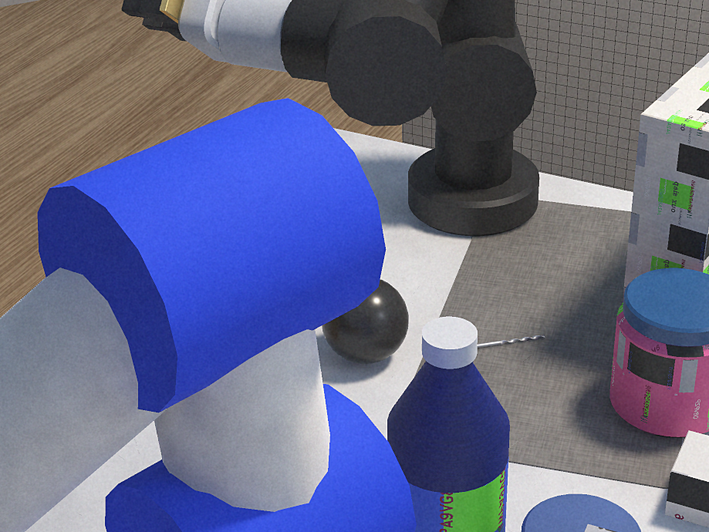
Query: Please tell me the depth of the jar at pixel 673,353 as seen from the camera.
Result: 93.8cm
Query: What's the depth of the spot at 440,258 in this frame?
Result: 118.8cm
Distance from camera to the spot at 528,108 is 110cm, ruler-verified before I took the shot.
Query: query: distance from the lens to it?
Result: 110cm
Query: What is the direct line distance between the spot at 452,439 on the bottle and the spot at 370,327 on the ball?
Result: 26.9cm
